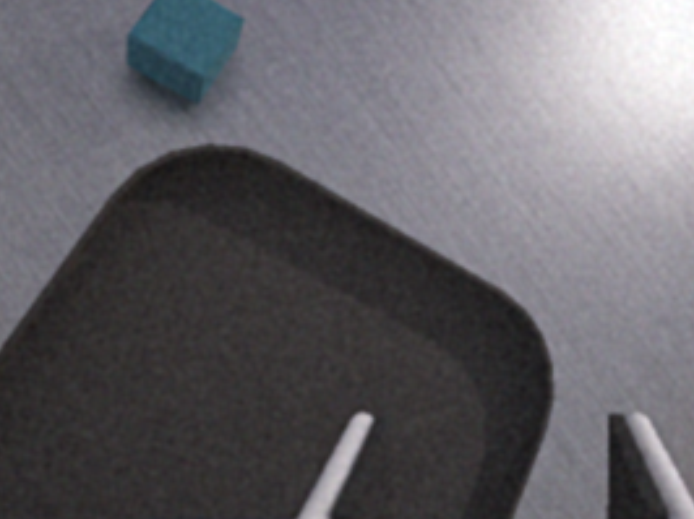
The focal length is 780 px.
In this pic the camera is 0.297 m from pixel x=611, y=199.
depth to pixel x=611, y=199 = 0.297 m.
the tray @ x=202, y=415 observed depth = 0.25 m.
